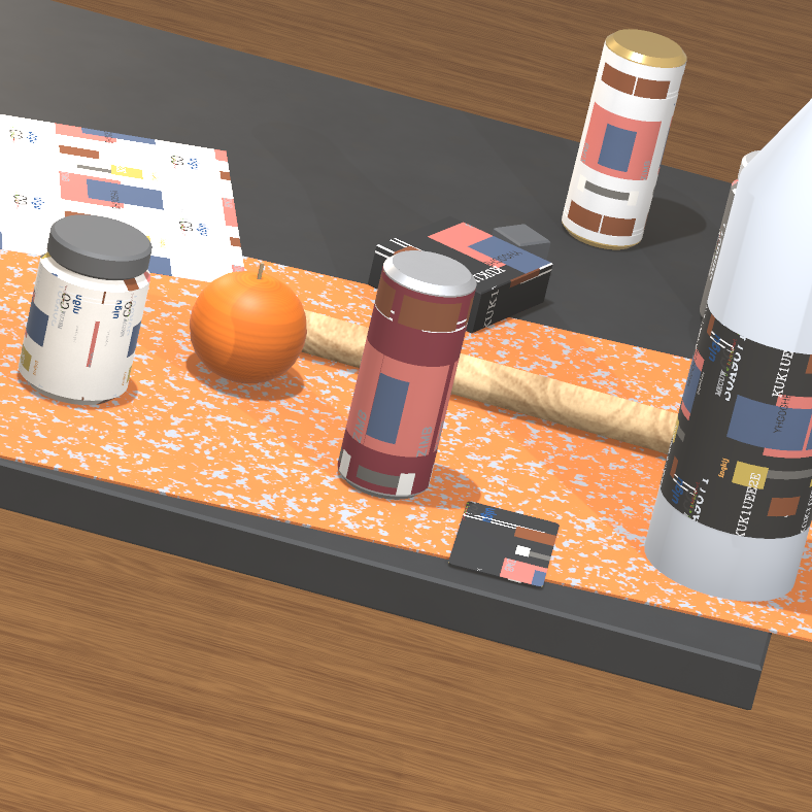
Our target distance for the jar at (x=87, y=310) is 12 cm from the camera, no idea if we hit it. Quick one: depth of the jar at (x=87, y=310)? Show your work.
True size ≈ 10.6 cm
Edges: (68, 402), (105, 218)
Size in the image = √((105 − 68)² + (402 − 218)²) = 188 px
Focal length ≈ 5420 px
Distance = focal length × true size ÷ size in the image = 5420 × 10.6 ÷ 188 = 305.6 cm
